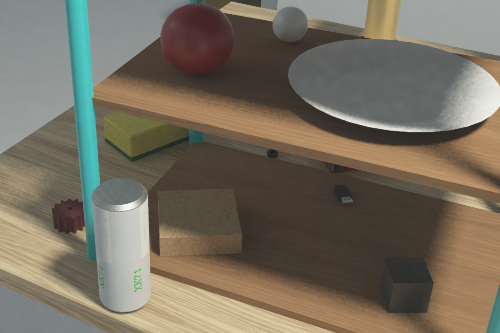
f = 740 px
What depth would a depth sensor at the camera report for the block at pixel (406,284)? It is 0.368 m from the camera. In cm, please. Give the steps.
Distance from the camera ≈ 36.8 cm (from the question)
Answer: 36.8 cm
